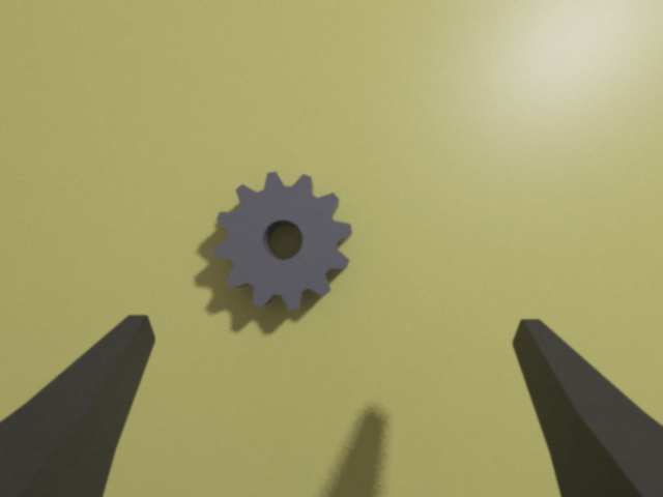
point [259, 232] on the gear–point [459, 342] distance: 3.5 in
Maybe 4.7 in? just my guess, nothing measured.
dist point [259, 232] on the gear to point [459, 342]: 3.5 in
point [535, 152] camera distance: 6.8 in
